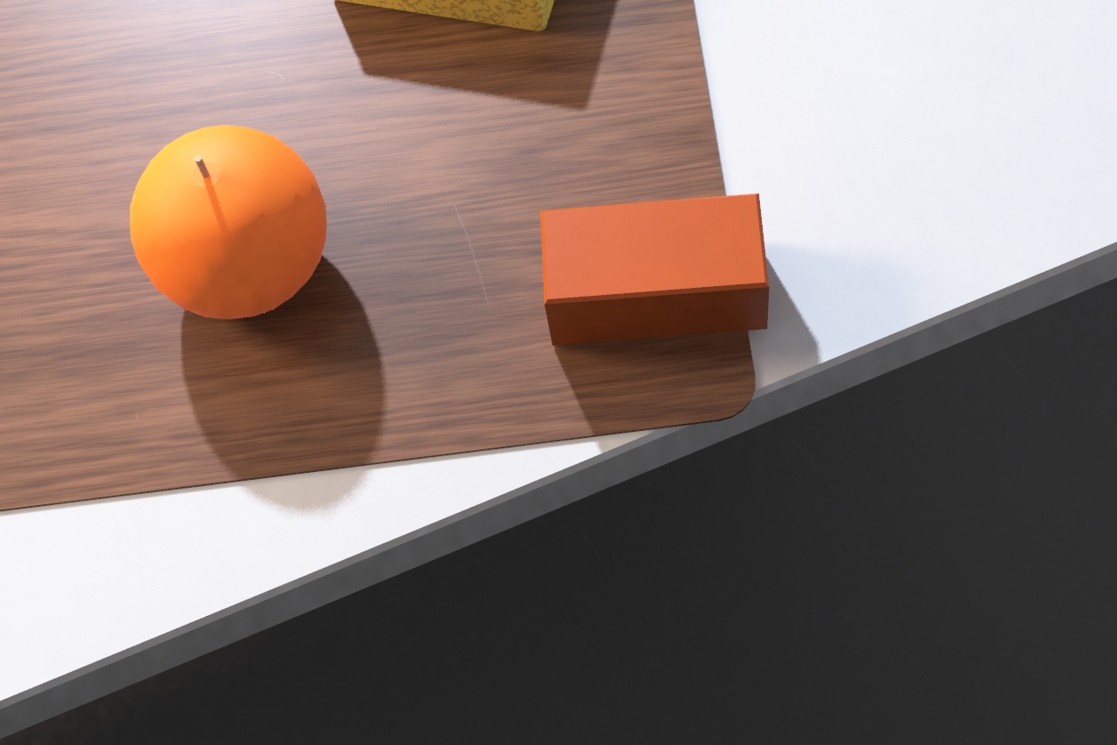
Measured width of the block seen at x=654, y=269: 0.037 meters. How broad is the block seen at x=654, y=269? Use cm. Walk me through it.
Physical size = 3.7 cm (given)
There's nothing to calculate: the width is 3.7 cm.
